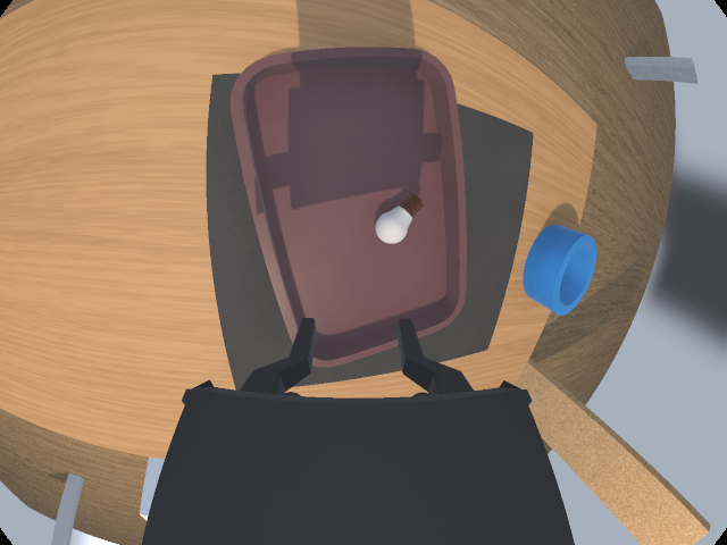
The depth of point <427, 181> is 206 mm.
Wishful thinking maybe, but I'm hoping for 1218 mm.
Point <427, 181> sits 206 mm from the camera.
